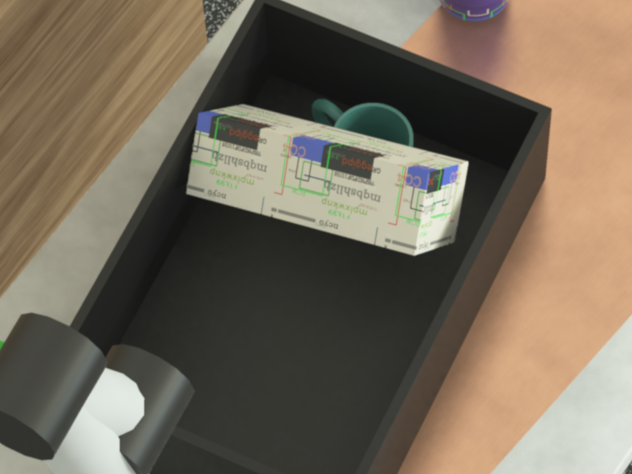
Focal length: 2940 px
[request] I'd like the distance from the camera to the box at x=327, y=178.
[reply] ~7.5ft.
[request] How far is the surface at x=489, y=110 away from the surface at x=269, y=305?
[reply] ~0.8ft.
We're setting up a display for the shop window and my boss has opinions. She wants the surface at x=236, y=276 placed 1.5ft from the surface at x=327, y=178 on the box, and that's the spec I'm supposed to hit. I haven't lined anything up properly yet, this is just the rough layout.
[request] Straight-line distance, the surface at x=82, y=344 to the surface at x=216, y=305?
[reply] ~1.6ft.
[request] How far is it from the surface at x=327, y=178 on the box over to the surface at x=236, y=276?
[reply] ~0.5ft.
